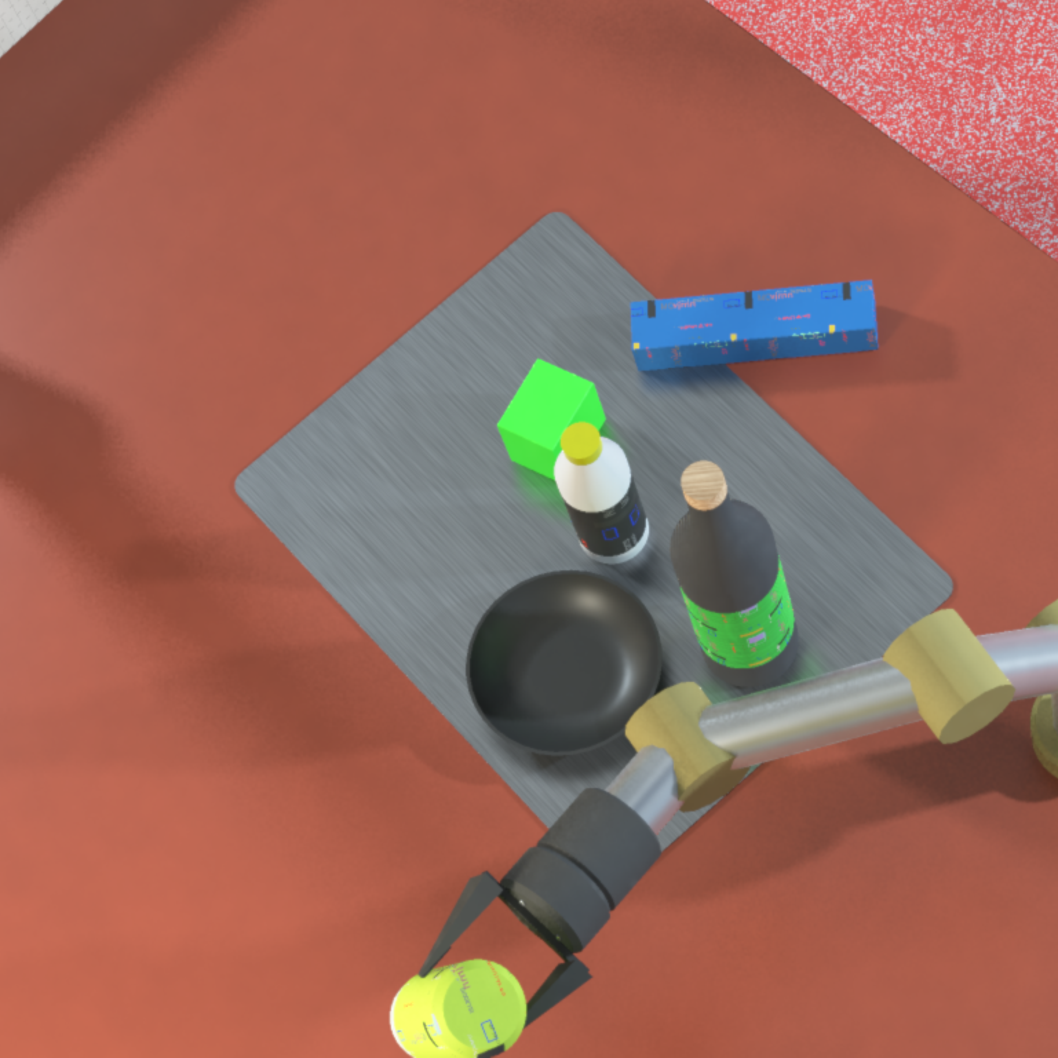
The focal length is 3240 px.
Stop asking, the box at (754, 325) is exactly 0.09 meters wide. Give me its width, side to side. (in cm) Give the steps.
True size = 9.0 cm (from the question)
No estimate is needed, so the answer is 9.0 cm.
